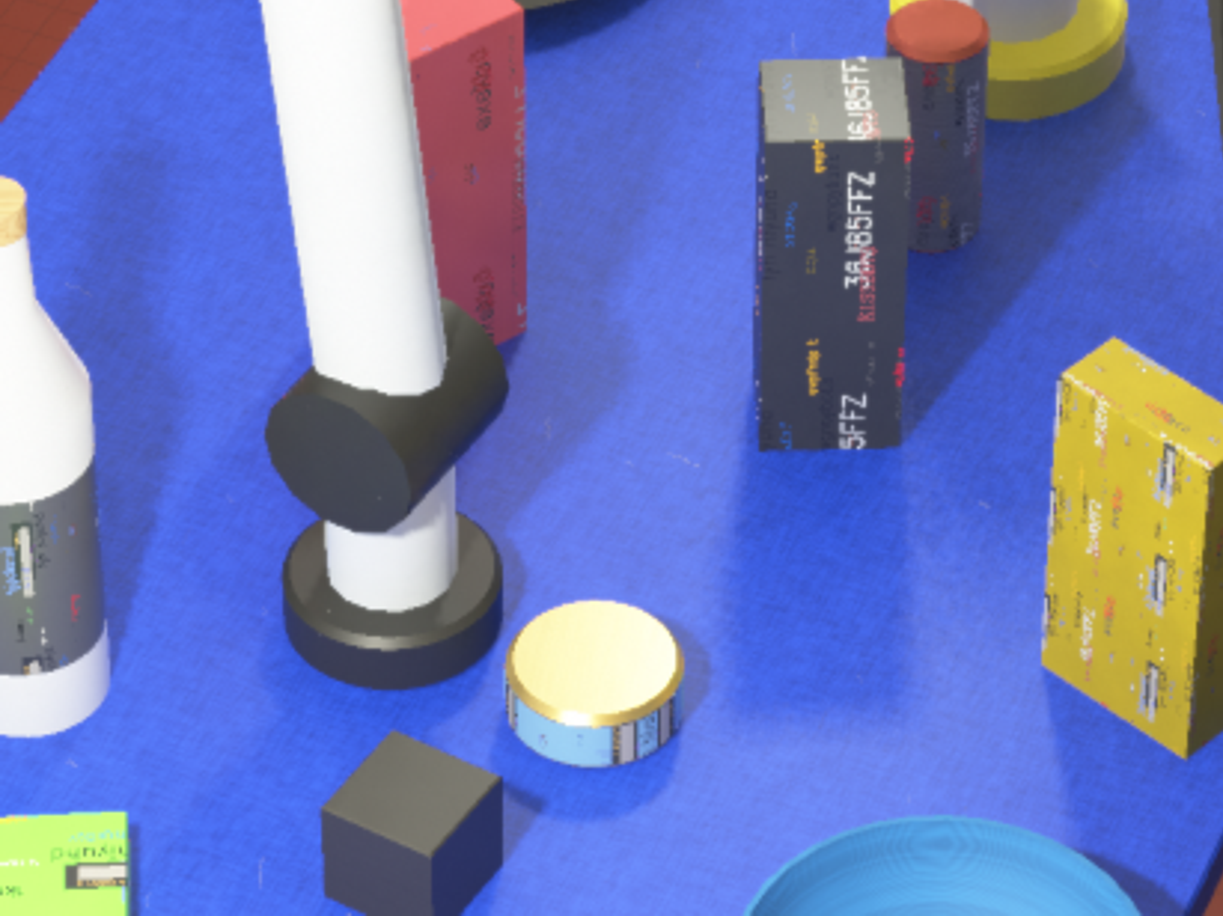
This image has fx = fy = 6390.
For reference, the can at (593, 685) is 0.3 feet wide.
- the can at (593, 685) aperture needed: 0.3 feet
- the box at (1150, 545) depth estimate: 10.8 feet
